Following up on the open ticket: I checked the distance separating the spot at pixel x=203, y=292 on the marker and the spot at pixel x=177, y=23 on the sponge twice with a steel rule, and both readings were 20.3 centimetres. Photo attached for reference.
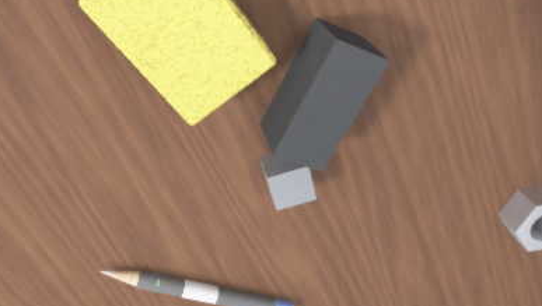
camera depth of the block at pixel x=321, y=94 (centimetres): 29.1
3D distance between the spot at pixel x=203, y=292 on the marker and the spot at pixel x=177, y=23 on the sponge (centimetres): 20.3
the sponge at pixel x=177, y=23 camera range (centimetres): 26.1
